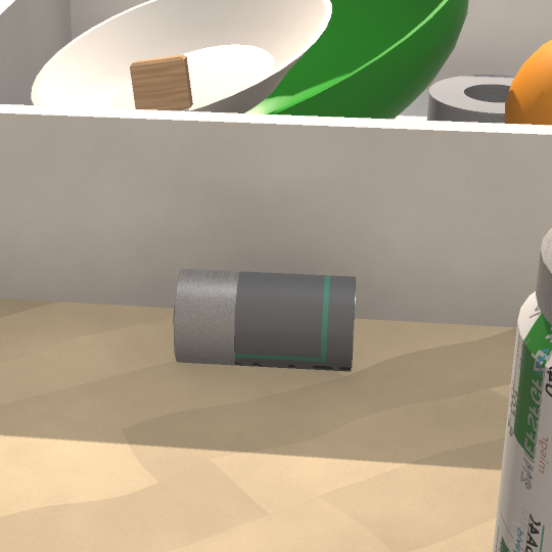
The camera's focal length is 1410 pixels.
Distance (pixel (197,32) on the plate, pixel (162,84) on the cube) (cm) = 11.2
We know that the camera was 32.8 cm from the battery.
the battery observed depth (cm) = 32.8
